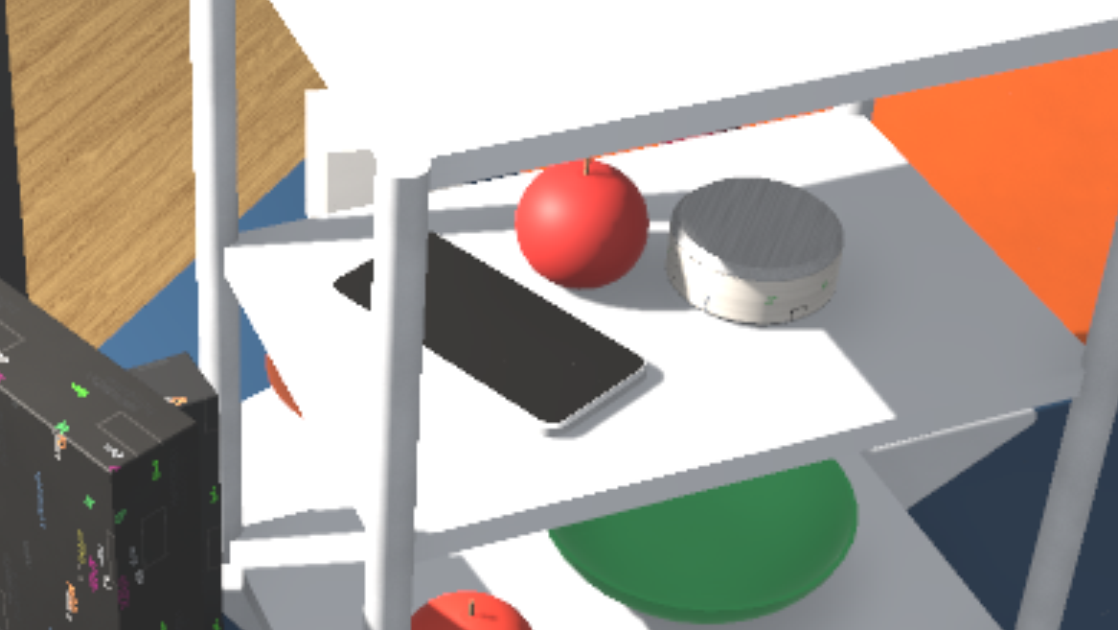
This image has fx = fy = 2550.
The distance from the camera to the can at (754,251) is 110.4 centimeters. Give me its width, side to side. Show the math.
Depth = 110.4 cm (your figure)
Endpoints: (668, 241), (839, 261)
Span in the image = sqrt((839 - 668)**2 + (261 - 241)**2) = 172 px
Physical span = depth * span in the image / focal length = 110.4 * 172 / 2550 = 7.4 cm
